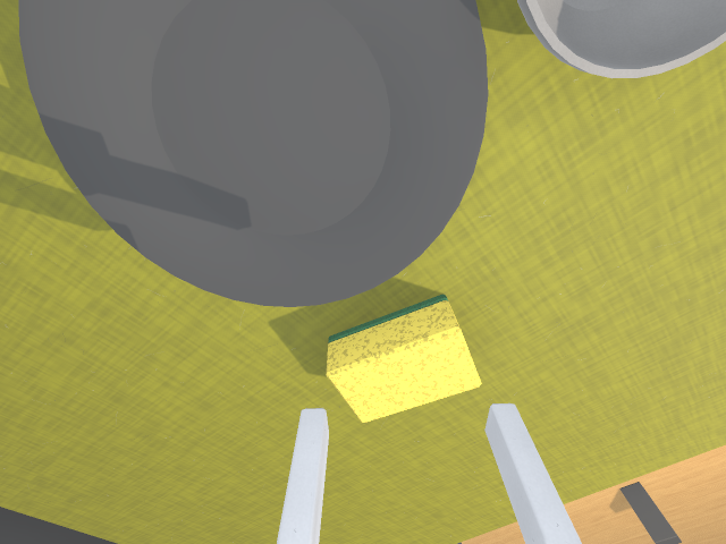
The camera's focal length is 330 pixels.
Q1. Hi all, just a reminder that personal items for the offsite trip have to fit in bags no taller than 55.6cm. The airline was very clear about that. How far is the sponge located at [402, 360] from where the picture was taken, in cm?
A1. 20.7

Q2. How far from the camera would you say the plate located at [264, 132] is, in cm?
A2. 16.5

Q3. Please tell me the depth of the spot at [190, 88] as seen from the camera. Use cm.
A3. 15.4

